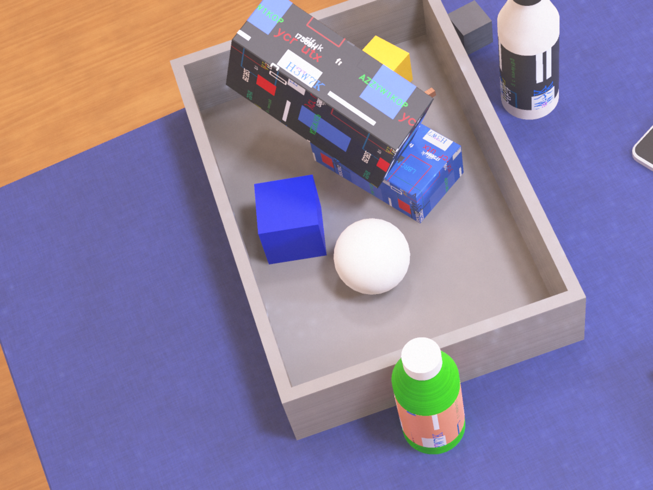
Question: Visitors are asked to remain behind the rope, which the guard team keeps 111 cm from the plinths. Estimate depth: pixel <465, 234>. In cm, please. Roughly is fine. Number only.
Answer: 123

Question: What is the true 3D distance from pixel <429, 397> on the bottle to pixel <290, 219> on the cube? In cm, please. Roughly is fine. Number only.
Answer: 24

